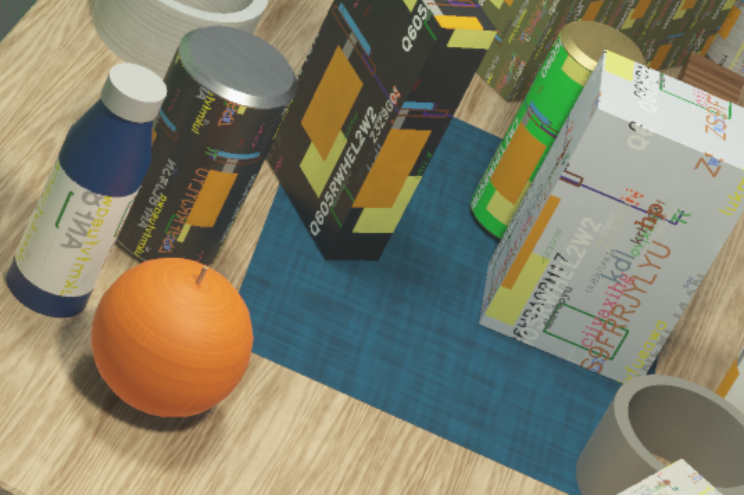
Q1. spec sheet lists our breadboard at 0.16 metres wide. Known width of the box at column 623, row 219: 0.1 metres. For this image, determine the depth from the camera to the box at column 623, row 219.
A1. ~1.57 metres

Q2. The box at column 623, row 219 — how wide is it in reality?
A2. 0.1 metres

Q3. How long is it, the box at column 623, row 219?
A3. ~0.16 metres

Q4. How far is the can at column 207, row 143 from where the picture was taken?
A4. ~1.5 metres

